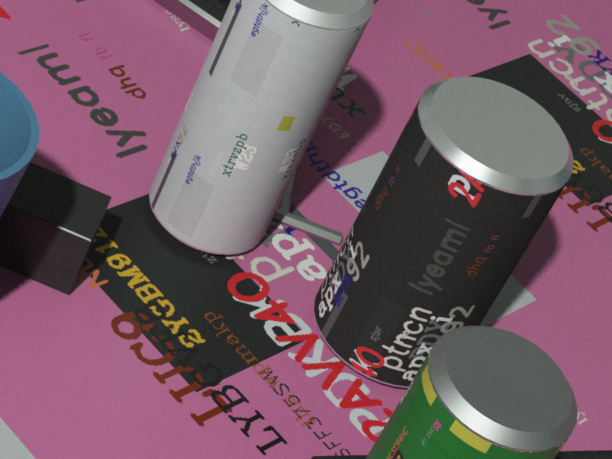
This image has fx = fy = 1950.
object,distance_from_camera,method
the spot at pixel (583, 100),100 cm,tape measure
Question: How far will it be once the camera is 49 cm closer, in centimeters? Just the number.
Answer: 51

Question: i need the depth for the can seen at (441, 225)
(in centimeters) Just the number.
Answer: 73.3

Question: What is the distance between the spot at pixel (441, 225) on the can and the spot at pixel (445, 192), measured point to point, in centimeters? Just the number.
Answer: 1.5

